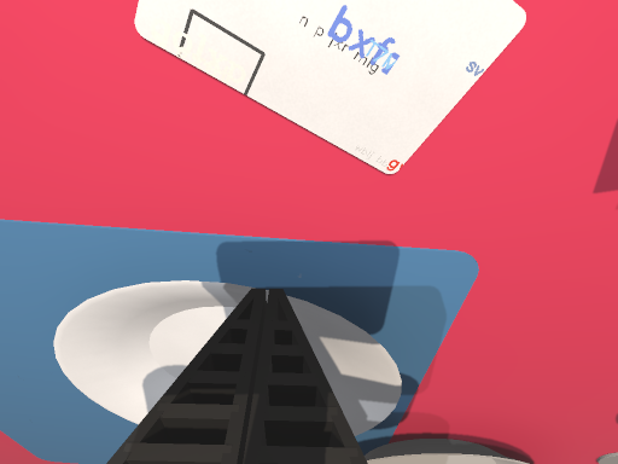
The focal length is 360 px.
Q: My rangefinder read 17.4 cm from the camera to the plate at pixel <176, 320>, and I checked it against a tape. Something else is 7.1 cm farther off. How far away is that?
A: It works out to 24.5 cm.
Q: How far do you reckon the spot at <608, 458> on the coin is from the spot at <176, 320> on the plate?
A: 33.2 cm
